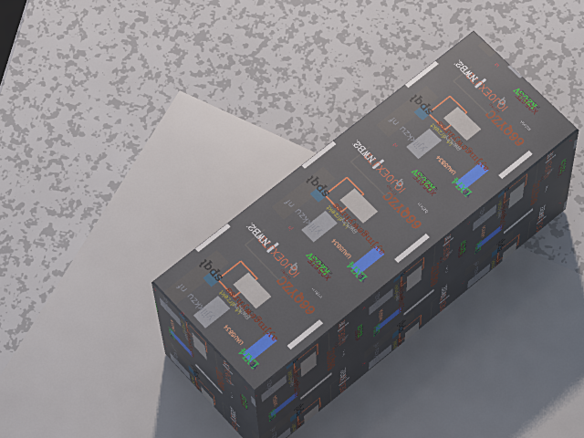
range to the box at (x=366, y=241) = 1050 mm
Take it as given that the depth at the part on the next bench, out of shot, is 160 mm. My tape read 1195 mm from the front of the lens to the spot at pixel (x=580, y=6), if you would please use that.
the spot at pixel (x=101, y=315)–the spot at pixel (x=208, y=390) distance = 71 mm
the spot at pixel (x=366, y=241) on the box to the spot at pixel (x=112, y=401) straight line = 149 mm
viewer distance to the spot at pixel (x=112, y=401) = 1107 mm
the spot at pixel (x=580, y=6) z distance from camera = 1195 mm
